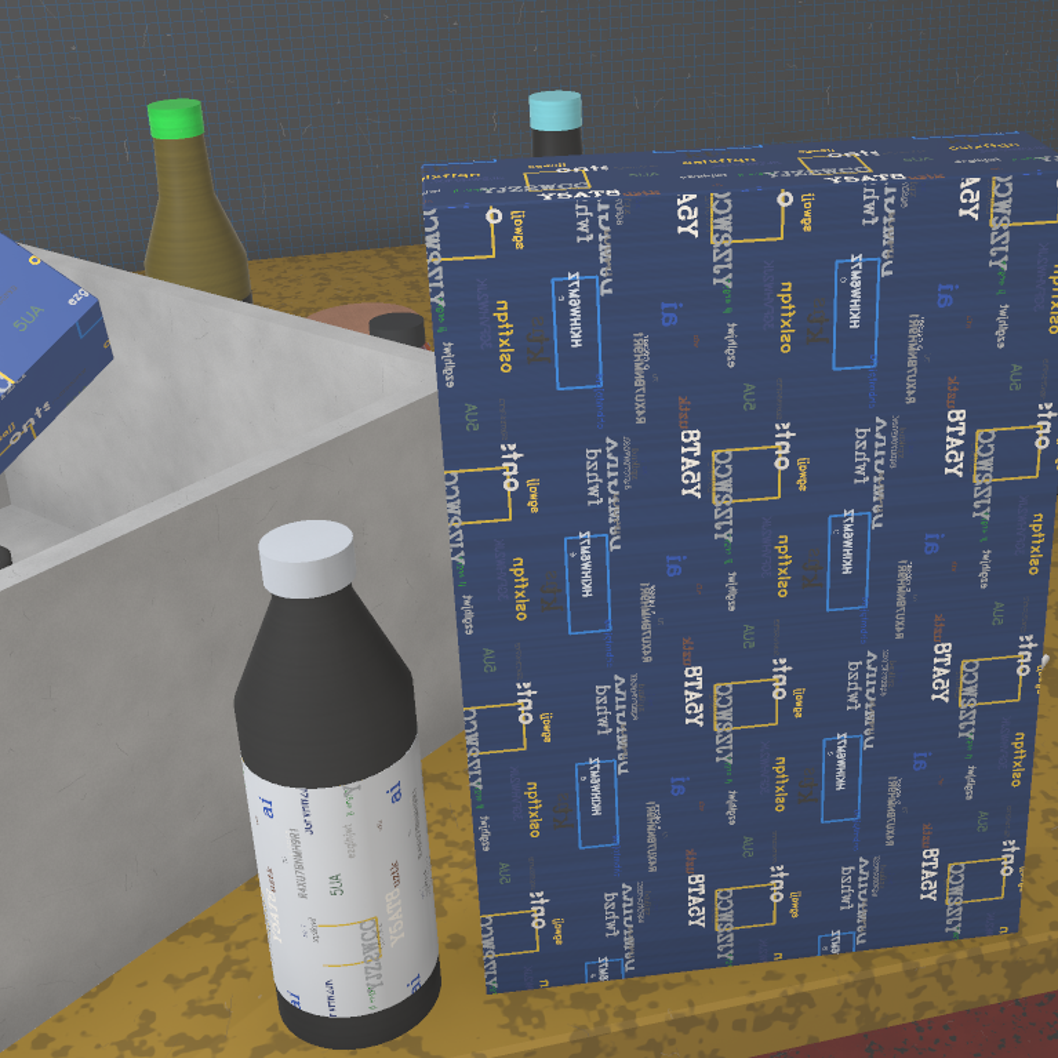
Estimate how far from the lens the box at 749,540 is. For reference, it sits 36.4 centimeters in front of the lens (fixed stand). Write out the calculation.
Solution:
Distance from the camera = 36.4 cm (from the question)
Answer: 36.4 cm
